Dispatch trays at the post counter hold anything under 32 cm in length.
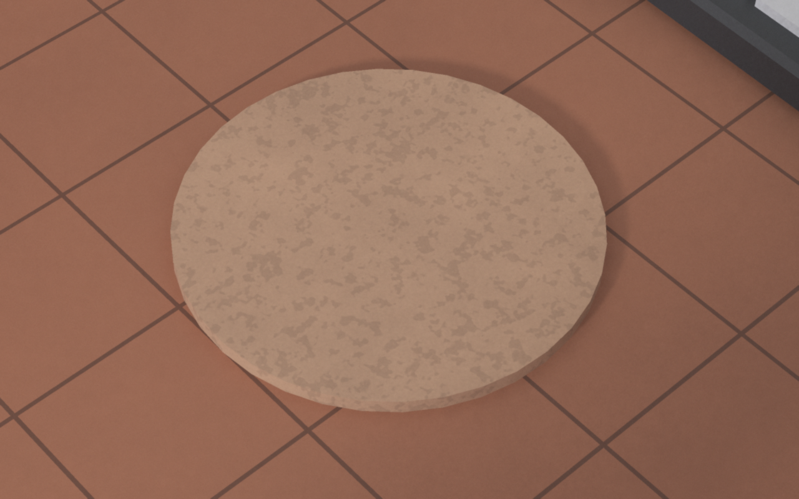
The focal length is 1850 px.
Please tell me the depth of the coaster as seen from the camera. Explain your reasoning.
Physical span ≈ 10.4 cm
Edge pixels: (170, 233), (606, 247)
Span in pixels = √((606 − 170)² + (247 − 233)²) = 436 px
Distance = focal length × physical span / span in pixels = 1850 × 10.4 / 436 = 44.1 cm
